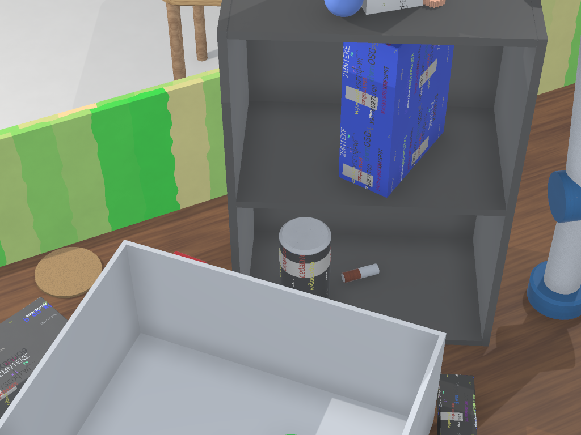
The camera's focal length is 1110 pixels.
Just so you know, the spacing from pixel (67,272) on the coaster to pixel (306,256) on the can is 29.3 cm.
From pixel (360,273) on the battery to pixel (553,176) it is 24.1 cm.
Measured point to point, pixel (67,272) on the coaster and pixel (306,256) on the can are 29.3 cm apart.
